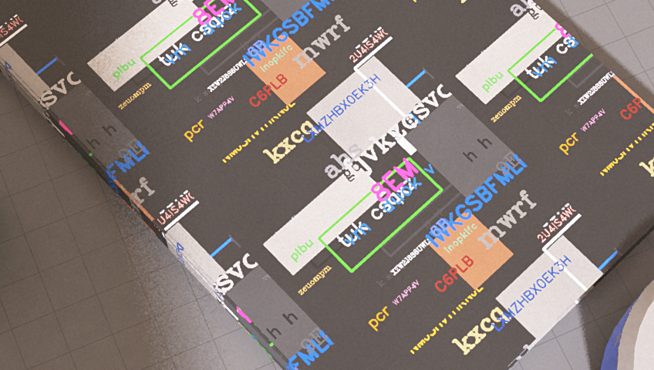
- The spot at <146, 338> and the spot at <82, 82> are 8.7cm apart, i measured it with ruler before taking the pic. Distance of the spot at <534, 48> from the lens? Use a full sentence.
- Seen from the camera, the spot at <534, 48> lies at a depth of 46cm.
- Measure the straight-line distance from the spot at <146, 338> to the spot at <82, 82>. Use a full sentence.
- The Euclidean distance from the spot at <146, 338> to the spot at <82, 82> measures 8.7cm.
